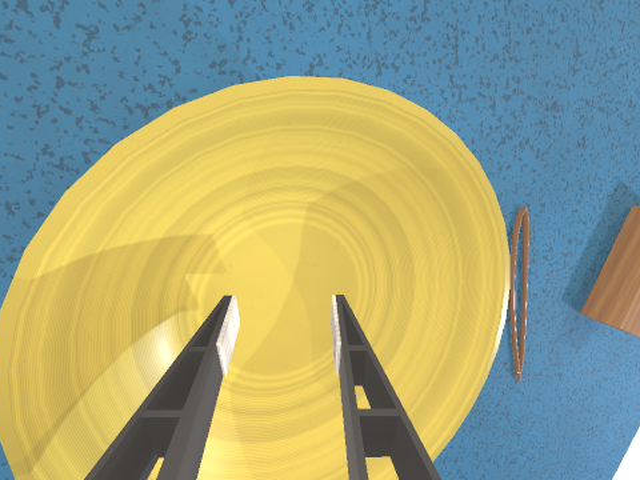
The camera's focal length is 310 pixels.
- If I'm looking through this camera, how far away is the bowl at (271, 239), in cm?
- 13.1 centimetres
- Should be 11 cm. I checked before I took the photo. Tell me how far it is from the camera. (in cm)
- 11 centimetres
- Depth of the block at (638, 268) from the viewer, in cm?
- 19.7 centimetres
